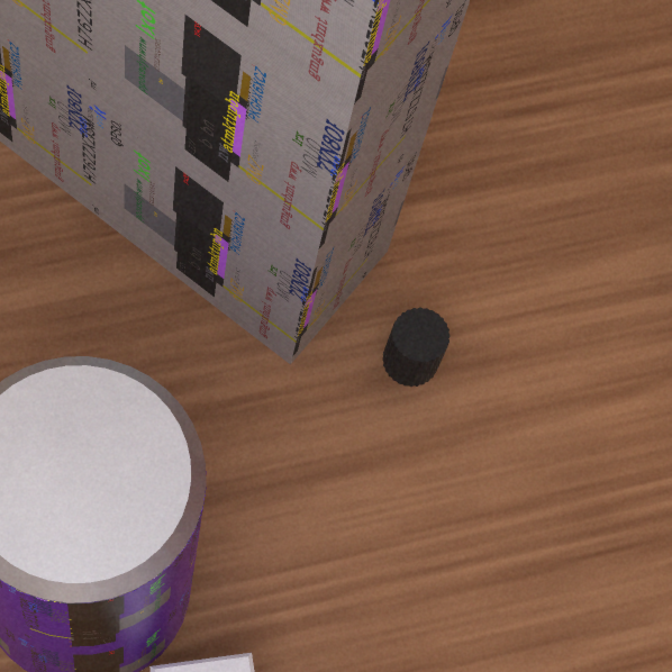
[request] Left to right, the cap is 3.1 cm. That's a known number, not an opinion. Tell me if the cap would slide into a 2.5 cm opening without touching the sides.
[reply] No
